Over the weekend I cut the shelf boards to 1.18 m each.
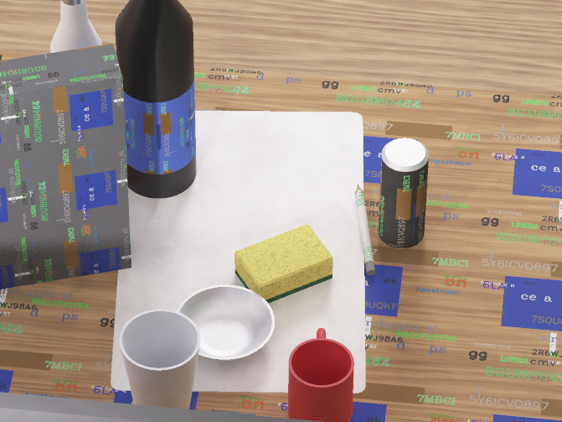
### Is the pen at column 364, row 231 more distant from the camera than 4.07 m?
no

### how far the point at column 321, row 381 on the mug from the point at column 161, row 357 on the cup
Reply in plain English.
Roughly 0.18 m.

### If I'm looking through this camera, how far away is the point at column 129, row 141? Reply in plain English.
It's about 3.37 m away.

